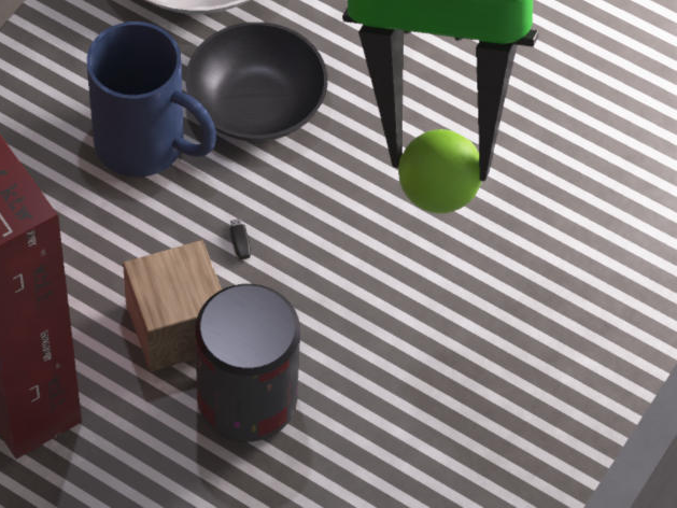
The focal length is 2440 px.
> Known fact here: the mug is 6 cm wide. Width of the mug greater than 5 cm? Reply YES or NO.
YES
